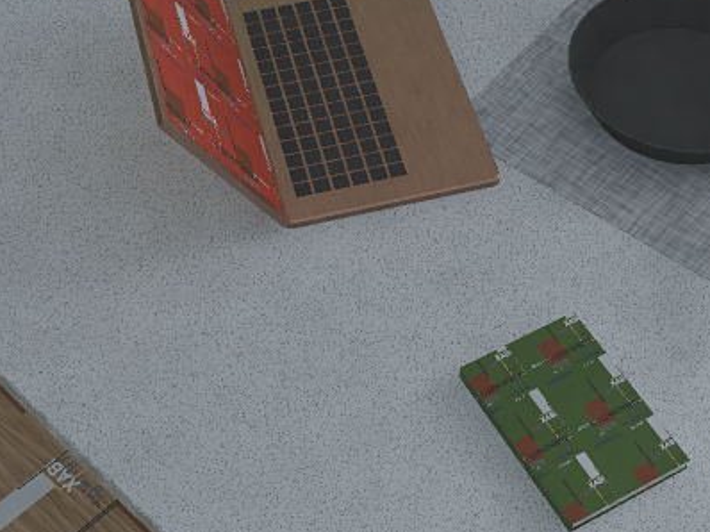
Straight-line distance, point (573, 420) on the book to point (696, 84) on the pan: 0.44 metres.
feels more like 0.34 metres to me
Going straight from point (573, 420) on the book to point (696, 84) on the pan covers 0.44 metres.
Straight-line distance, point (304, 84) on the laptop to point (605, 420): 0.49 metres.
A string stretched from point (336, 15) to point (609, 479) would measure 0.61 metres.
